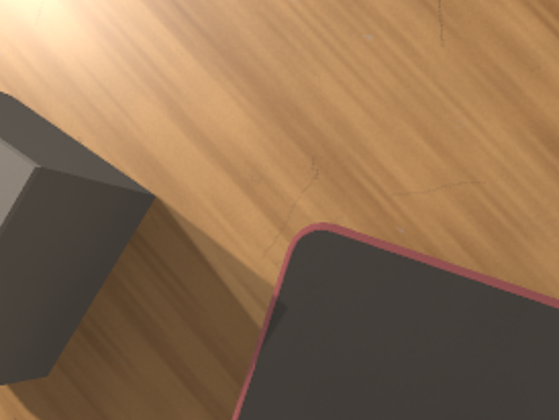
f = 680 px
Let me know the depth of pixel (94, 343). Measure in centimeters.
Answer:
About 19.3 cm
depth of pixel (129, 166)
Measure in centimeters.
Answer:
About 19.5 cm
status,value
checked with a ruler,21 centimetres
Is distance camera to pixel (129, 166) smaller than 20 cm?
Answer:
No
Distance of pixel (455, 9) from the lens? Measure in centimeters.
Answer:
About 18.2 cm
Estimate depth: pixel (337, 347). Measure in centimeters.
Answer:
About 17.4 cm
